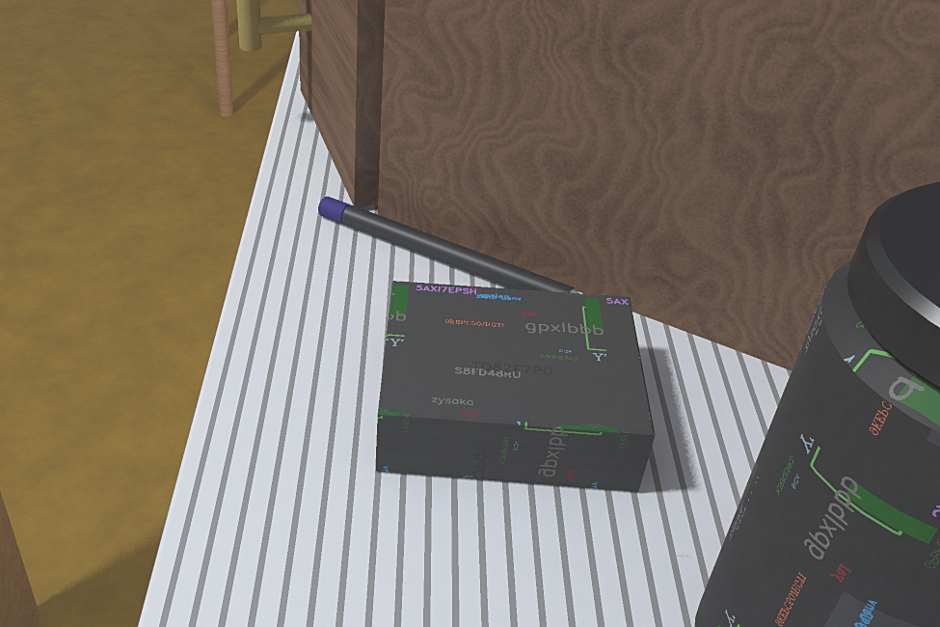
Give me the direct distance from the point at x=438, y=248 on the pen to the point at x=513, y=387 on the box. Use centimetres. approximately 11.2 centimeters
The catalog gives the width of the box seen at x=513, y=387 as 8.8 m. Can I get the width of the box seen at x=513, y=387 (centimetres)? Roughly 8.8 centimeters. The 8.8 m figure must have the wrong number or unit.
